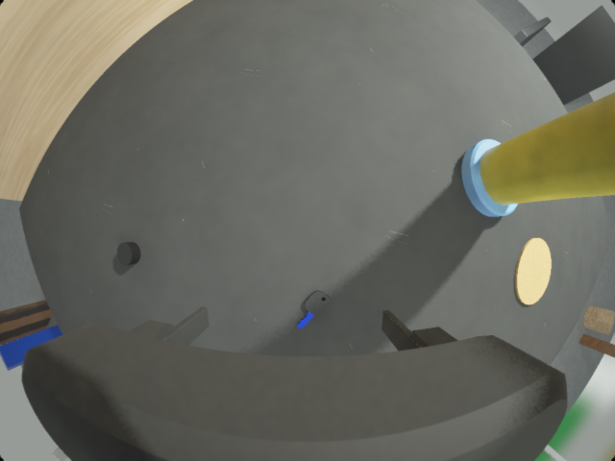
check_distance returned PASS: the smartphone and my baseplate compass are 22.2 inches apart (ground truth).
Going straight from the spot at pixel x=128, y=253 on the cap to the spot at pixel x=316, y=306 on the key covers 8.1 inches.
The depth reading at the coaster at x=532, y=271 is 8.5 inches.
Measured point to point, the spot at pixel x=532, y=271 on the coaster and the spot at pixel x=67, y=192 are 26.4 inches apart.
